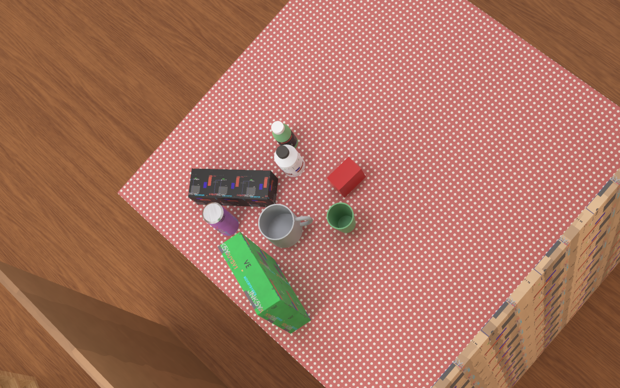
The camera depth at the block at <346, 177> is 2.35 meters.
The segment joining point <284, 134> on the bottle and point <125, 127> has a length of 1.41 meters.
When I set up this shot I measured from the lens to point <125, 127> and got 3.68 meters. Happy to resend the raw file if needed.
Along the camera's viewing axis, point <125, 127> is 3.68 meters out.
